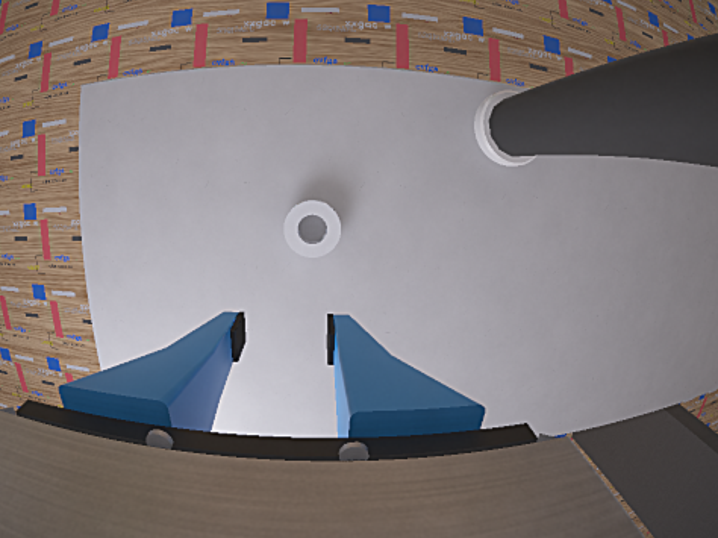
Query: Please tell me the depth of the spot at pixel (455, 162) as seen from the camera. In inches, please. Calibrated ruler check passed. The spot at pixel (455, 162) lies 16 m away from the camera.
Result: 16 m can't be right. It looks like about 16.5 inches.
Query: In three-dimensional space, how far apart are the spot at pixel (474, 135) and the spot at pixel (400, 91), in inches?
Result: 4 inches.
